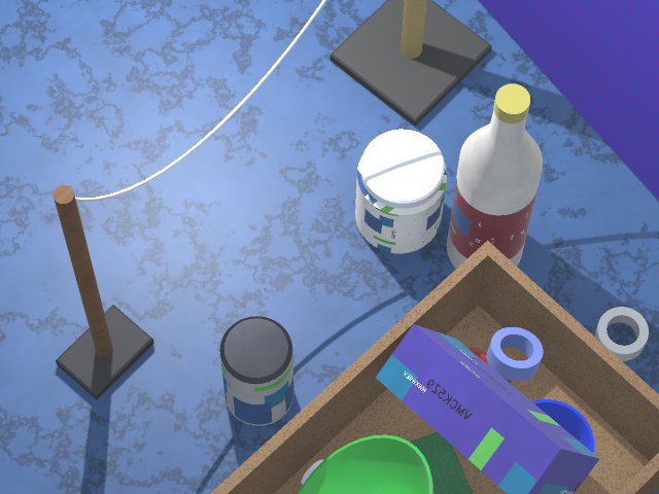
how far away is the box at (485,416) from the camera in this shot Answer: 167 cm
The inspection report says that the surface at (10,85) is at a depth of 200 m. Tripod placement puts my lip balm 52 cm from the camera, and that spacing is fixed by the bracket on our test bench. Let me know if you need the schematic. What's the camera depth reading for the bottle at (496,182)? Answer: 173 cm
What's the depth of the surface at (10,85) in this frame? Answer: It looks closer to 200 cm, so I'd double-check that 200 m.
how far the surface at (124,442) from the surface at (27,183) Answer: 30 cm
